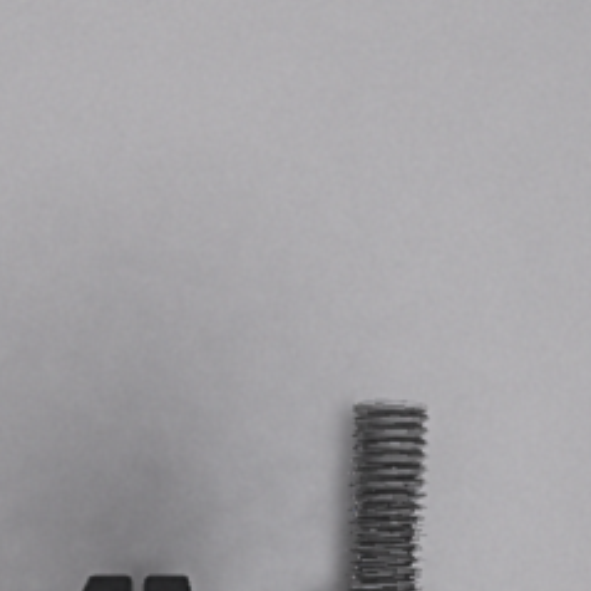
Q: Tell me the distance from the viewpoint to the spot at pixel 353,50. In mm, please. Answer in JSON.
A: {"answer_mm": 117}
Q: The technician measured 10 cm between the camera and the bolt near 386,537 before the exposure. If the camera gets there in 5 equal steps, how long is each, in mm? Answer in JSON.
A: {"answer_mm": 20}
